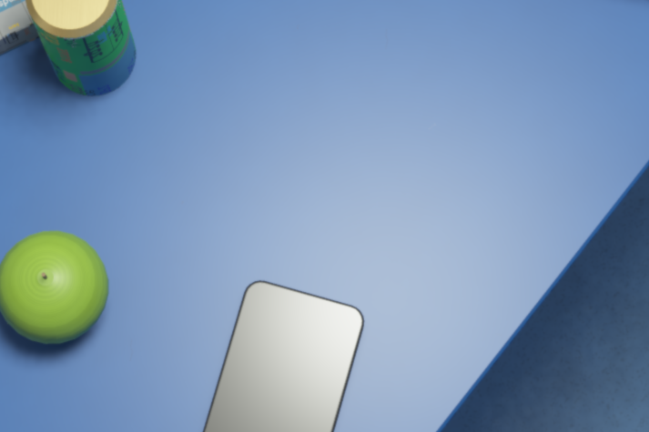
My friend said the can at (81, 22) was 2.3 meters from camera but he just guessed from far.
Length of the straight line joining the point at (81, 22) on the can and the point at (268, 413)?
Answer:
0.26 meters.
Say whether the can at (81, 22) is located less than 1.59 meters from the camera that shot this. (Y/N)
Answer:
Y.
